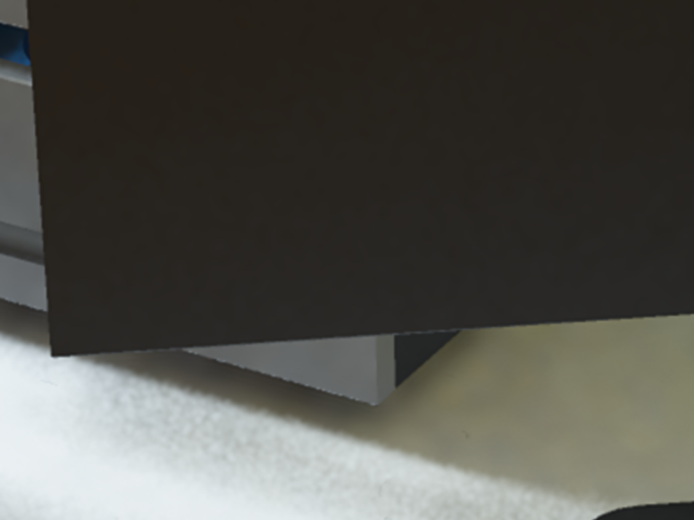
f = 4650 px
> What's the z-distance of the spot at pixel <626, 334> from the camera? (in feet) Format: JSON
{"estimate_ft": 5.5}
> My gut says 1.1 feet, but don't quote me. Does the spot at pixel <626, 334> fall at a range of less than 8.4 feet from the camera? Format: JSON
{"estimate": true}
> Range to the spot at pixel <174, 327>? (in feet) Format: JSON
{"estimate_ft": 4.6}
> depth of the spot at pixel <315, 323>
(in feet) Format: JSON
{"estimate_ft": 4.6}
